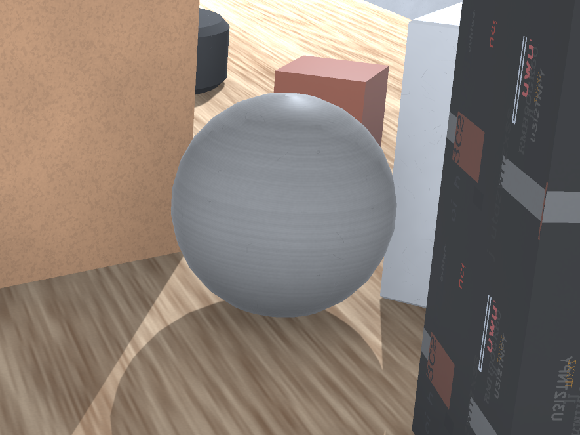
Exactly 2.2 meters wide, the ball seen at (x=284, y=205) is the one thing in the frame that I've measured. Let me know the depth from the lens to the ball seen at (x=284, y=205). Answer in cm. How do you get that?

2.2 meters can't be right, so I'll go by the picture.
Actual size ≈ 6.4 cm
Opposite edges: (179, 247), (387, 162)
Apparent size = √((387 - 179)² + (247 - 162)²) = 225 px
Focal length ≈ 1260 px
Depth = focal length · actual size / apparent size = 1260 · 6.4 / 225 = 35.8 cm
